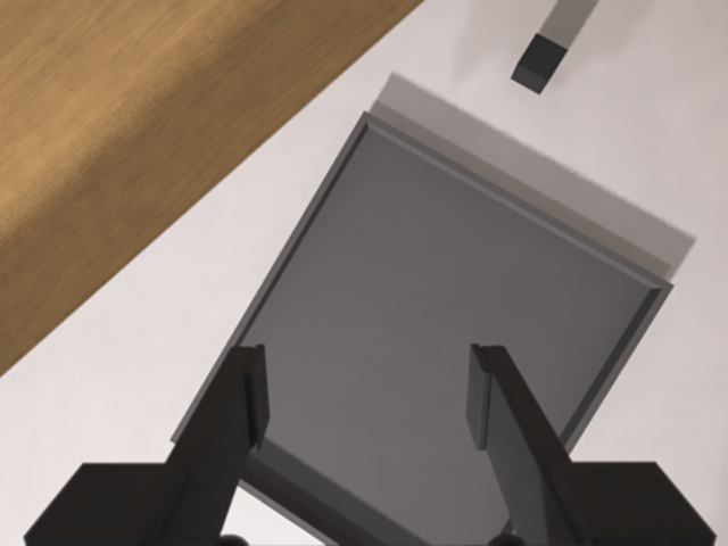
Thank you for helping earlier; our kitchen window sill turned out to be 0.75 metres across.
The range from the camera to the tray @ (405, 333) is 0.37 metres.
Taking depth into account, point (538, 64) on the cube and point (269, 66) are 0.96 metres apart.
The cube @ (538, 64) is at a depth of 0.34 metres.
